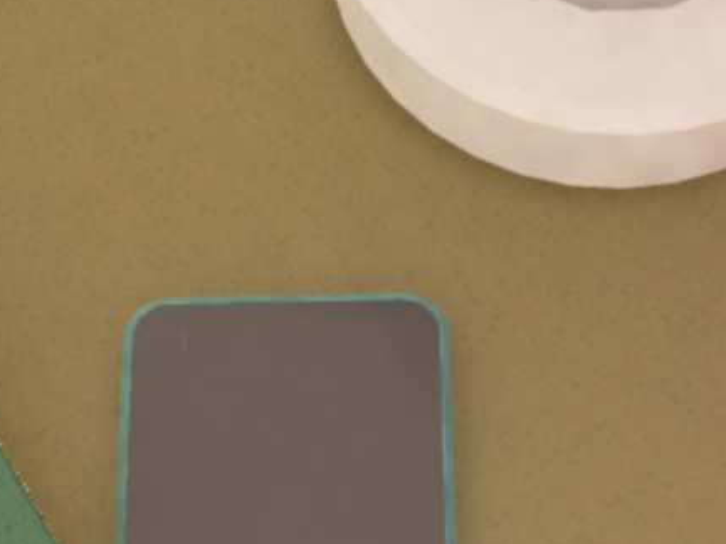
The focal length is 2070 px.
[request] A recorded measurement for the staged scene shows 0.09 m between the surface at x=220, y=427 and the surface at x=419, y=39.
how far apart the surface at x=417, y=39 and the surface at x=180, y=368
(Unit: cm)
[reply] 8.4 centimeters.
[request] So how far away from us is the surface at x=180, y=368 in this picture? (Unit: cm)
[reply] 43 centimeters.
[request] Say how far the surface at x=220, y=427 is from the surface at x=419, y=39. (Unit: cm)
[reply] 9 centimeters.
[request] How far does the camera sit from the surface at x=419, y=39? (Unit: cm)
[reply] 43 centimeters.
